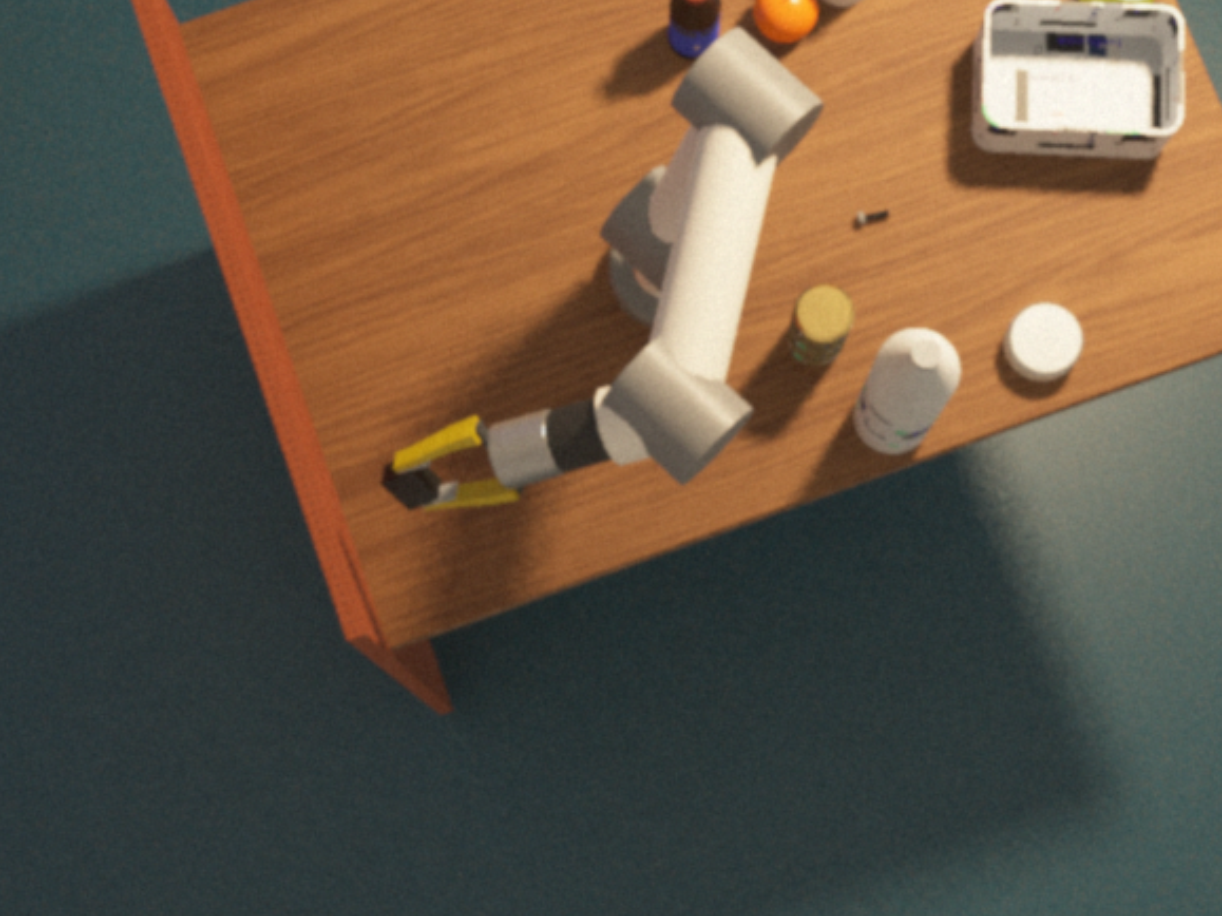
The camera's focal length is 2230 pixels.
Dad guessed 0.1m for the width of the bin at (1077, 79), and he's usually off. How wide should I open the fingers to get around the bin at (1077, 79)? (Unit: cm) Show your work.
Distance: about 253.4 cm
Opposite edges: (973, 74), (1182, 83)
Size in the image = sqrt((1182 - 973)^2 + (83 - 74)^2) = 209 px
Actual size = distance * size in the image / focal length = 253.4 * 209 / 2230 = 23.7 cm
